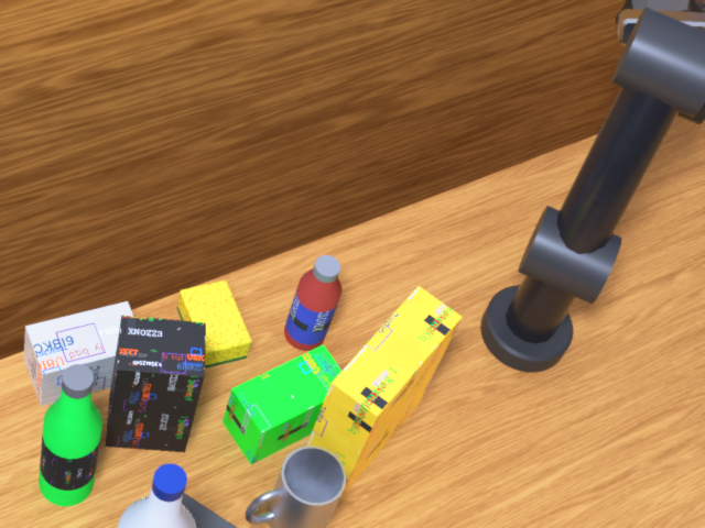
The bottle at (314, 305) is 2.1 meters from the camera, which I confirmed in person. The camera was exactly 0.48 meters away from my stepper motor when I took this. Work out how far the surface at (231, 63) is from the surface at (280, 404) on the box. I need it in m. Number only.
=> 0.79
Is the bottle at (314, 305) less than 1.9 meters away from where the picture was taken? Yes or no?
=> no
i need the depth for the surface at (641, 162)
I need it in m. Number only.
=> 1.97
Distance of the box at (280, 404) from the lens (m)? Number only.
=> 2.02
